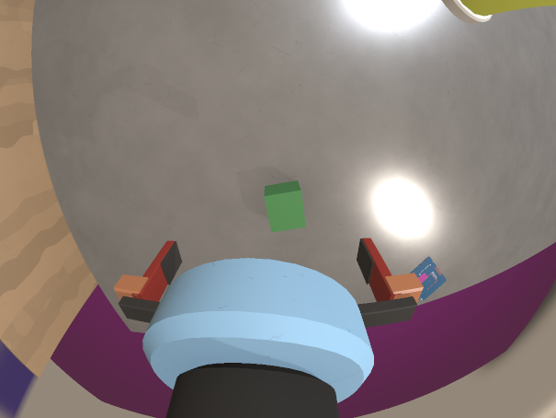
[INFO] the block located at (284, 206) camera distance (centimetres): 20.9
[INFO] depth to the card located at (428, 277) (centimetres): 29.6
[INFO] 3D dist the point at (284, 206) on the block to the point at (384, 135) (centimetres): 12.2
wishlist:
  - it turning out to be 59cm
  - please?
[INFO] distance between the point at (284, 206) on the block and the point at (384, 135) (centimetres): 12.2
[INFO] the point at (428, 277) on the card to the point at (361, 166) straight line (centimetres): 21.8
